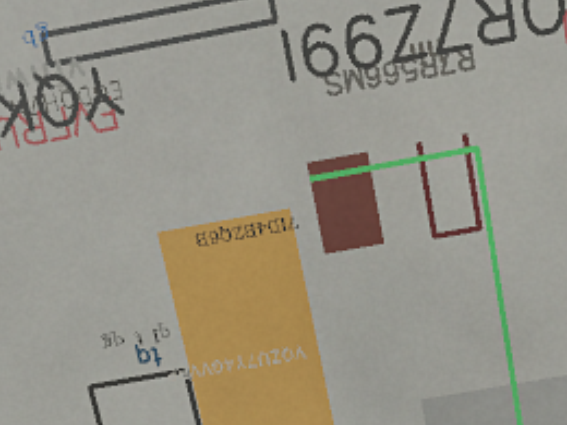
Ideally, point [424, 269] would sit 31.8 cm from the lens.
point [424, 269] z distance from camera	13.4 cm
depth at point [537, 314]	13.1 cm
